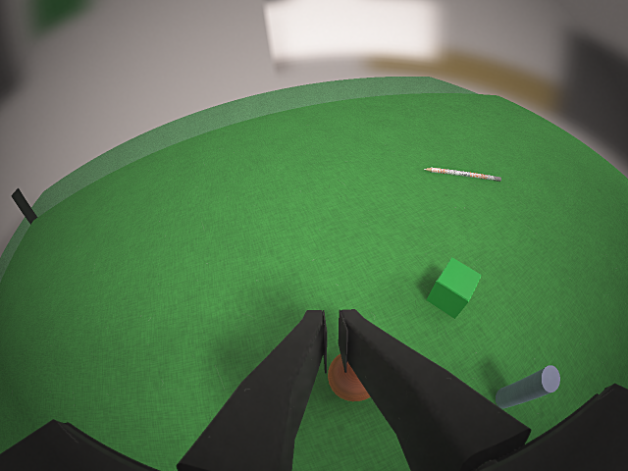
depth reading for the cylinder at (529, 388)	9.3 cm
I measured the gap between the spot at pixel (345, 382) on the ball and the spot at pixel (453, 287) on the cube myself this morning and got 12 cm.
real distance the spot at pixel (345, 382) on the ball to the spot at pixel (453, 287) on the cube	12 cm
